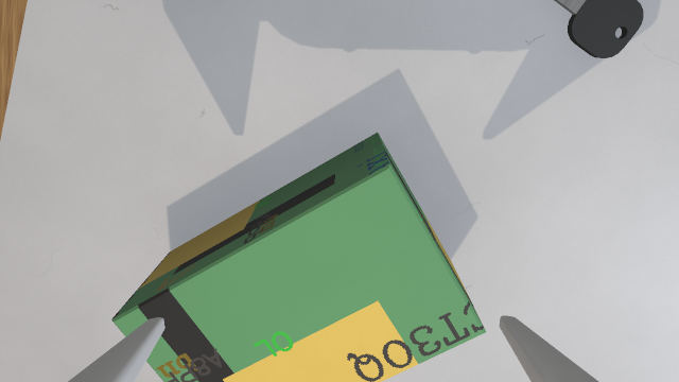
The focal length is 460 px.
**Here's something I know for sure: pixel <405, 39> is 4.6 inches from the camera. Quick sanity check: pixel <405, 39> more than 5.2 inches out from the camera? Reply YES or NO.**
NO.

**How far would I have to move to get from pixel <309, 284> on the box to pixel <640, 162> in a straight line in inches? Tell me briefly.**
It comes to 3.9 inches.

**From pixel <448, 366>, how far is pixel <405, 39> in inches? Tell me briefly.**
It comes to 4 inches.

